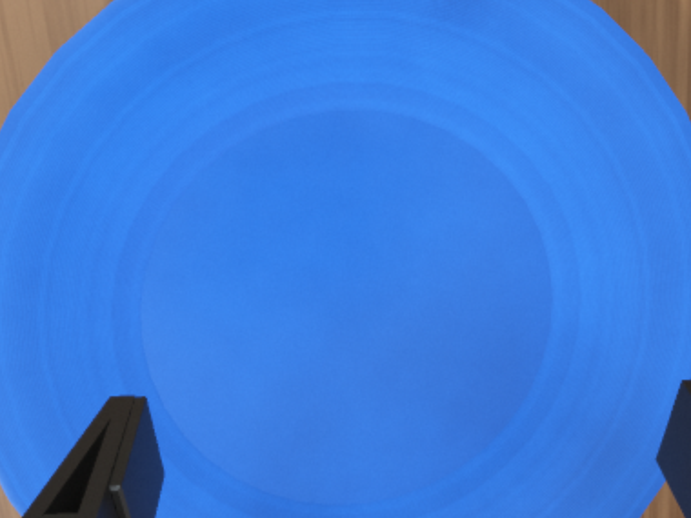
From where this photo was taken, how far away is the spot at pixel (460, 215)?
20.6 cm
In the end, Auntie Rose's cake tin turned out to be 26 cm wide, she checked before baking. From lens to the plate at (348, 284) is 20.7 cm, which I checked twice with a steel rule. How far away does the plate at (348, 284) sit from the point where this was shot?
20.7 cm
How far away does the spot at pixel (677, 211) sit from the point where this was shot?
20.2 cm
